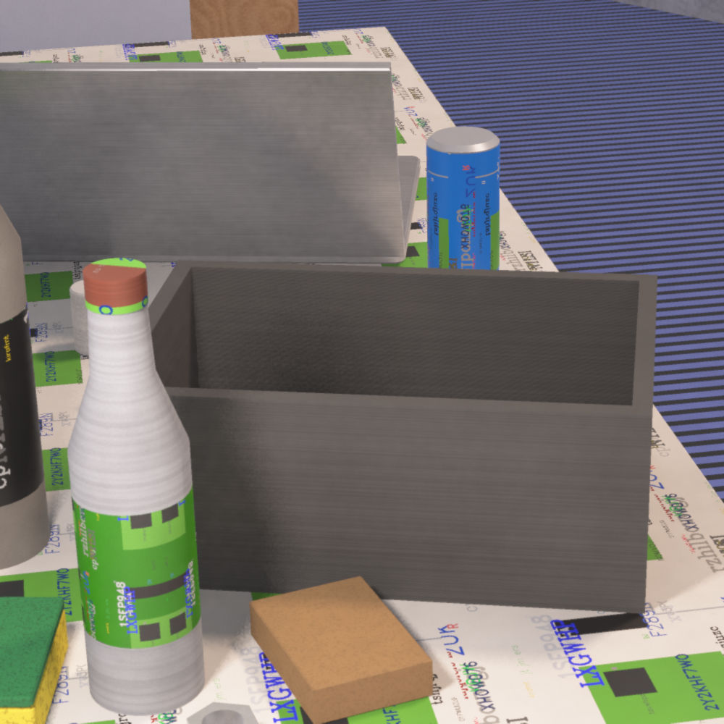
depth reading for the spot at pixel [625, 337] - 123.5 centimeters.
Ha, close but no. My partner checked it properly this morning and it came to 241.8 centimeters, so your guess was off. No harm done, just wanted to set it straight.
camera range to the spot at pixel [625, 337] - 241.8 centimeters.
